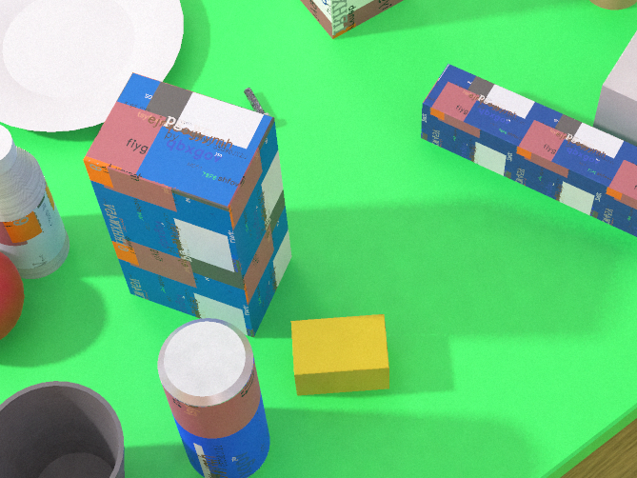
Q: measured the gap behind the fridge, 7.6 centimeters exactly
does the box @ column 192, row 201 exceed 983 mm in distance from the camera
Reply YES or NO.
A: NO
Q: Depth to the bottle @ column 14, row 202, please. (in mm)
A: 872 mm
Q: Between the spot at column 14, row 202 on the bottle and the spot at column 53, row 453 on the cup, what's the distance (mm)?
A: 159 mm
